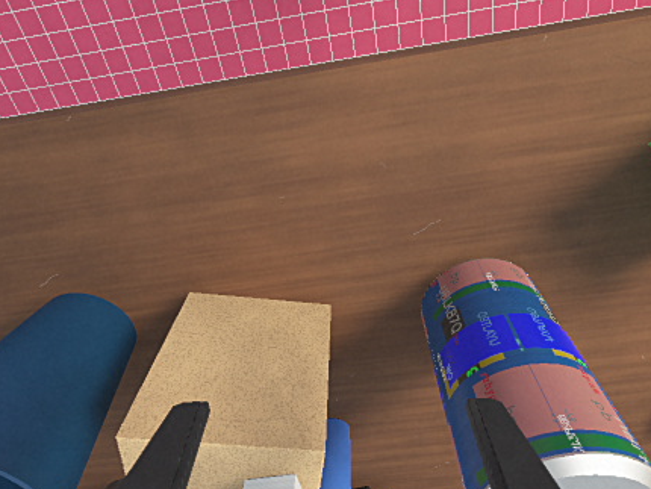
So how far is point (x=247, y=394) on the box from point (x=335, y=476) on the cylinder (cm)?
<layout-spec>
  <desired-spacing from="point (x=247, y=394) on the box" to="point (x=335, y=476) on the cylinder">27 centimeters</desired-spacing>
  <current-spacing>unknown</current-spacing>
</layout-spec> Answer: about 11.6 cm
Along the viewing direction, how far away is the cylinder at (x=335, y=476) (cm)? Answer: about 26.7 cm
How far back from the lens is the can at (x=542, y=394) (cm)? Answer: about 15 cm
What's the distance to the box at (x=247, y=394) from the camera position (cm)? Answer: about 19.2 cm
